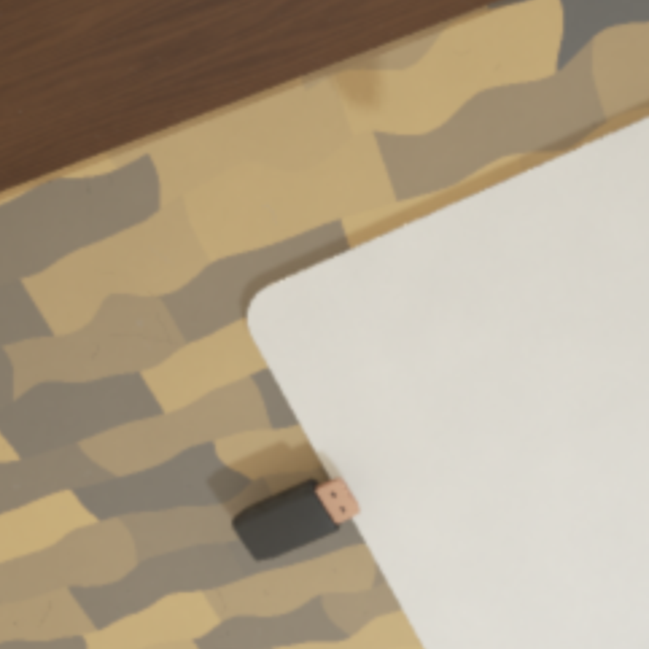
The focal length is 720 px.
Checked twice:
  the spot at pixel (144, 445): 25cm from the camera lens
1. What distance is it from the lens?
25cm
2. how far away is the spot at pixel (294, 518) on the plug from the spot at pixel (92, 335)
About 8.5cm
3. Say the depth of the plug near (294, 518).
About 23.5cm
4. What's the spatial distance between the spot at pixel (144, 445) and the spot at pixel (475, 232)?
About 12.9cm
